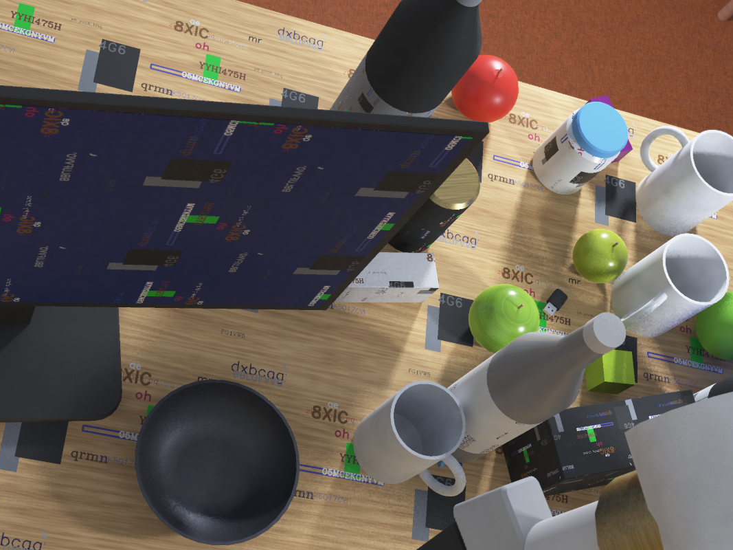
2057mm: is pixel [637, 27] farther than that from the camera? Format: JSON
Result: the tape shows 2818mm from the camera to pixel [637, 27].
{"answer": true}
